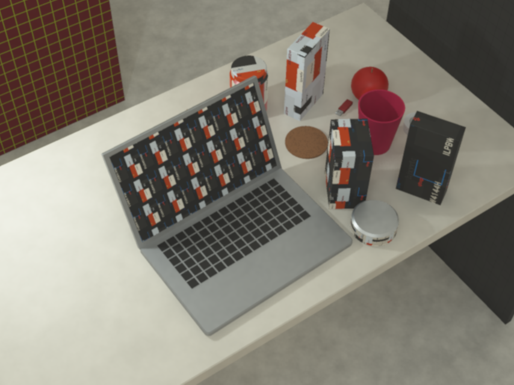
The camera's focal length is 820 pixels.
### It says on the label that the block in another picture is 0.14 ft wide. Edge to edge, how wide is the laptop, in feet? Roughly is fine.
1 ft

